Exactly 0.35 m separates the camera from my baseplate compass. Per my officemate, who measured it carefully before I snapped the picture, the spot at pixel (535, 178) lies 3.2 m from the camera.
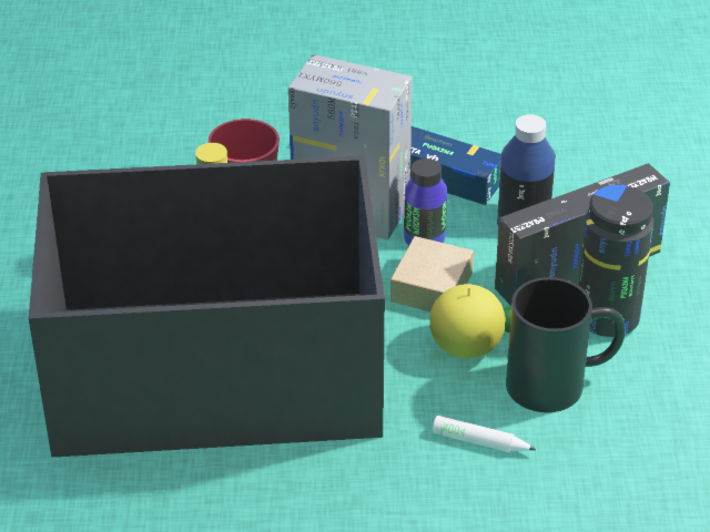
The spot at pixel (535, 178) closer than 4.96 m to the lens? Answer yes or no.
Yes
